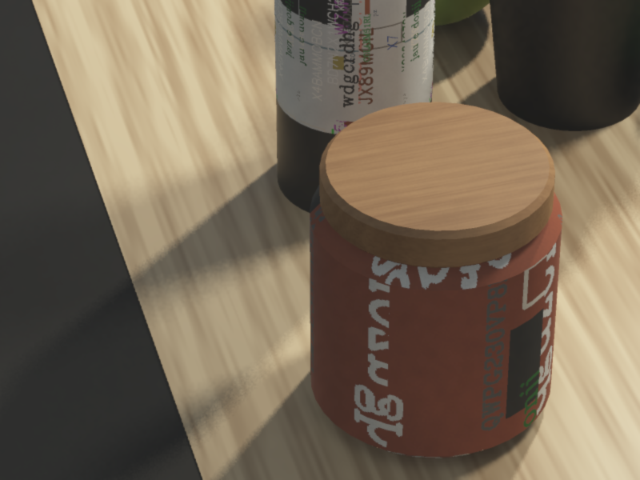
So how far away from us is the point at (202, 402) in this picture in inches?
Looks like 34.9 inches.

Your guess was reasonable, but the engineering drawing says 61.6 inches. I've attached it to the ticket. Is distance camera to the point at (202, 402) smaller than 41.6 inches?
nope

